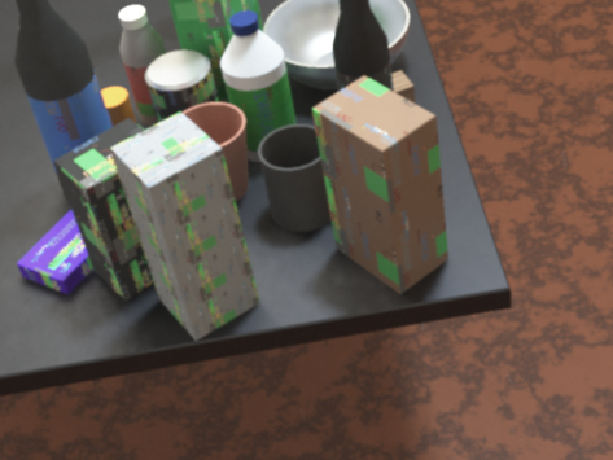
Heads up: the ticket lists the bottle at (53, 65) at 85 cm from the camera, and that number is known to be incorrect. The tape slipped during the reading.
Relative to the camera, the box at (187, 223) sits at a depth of 104.5 cm.
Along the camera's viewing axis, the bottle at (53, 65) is 117.6 cm out.
